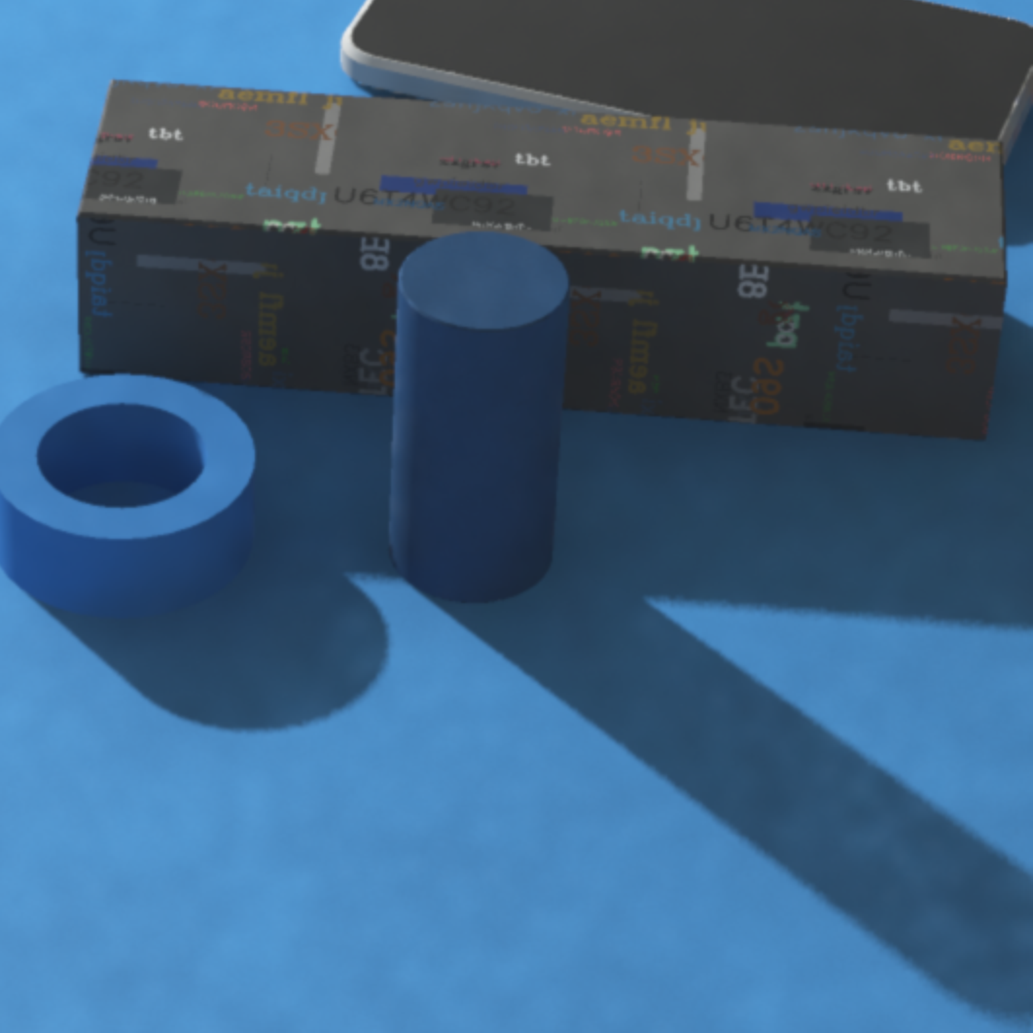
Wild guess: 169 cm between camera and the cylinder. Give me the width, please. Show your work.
Depth ≈ 82.3 cm
Opposite edges: (393, 414), (560, 420)
Span in pixels = √((560 − 393)² + (420 − 414)²) = 167 px
Focal length ≈ 4500 px
Real span = depth × span in pixels ÷ focal length = 82.3 × 167 ÷ 4500 = 3.1 cm
